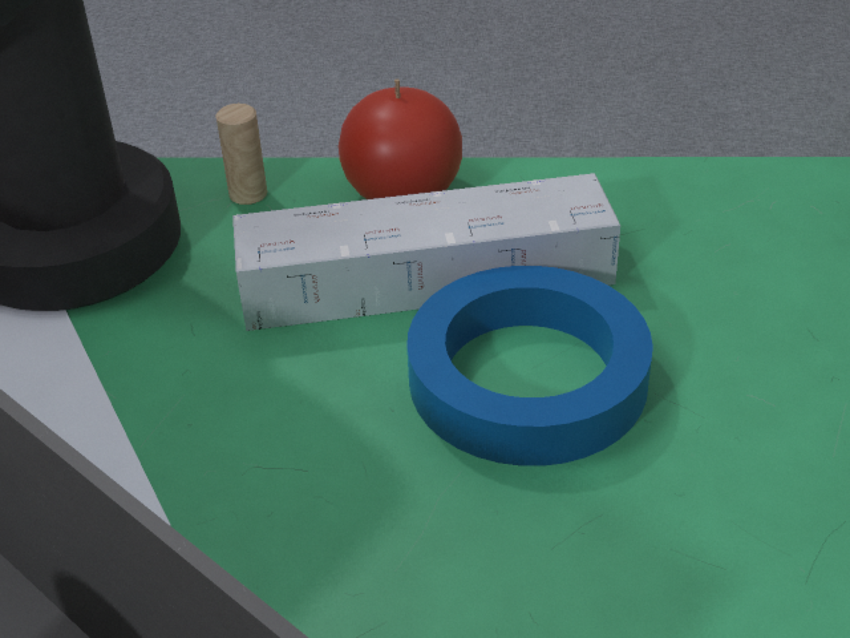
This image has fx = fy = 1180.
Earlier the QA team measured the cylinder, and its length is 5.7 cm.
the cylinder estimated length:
5.7 cm
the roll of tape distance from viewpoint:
50.1 cm
